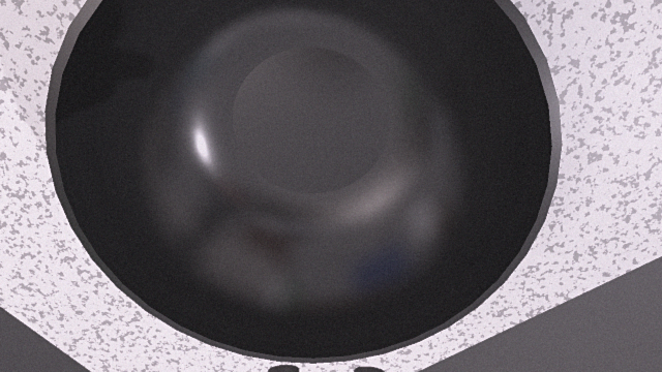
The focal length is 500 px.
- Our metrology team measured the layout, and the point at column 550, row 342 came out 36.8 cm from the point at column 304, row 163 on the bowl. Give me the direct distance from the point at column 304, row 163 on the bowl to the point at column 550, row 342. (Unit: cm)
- 36.8 cm
